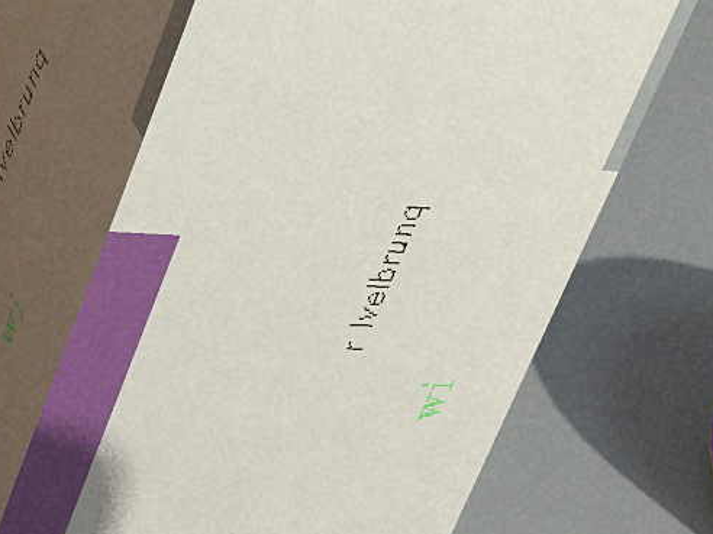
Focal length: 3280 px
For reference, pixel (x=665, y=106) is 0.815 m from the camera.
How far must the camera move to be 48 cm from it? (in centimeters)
Going by the figure you gave, it's 33.5 cm.
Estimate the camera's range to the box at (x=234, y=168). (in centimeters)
The box at (x=234, y=168) sits 48 cm from the camera.
